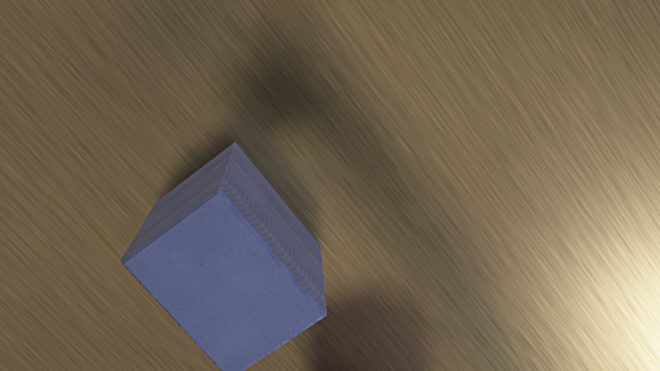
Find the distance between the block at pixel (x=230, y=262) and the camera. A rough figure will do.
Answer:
19 centimetres
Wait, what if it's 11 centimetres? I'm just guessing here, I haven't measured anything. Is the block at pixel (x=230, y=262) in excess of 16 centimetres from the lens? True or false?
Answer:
true
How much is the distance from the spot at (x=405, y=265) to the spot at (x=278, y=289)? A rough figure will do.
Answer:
8 centimetres
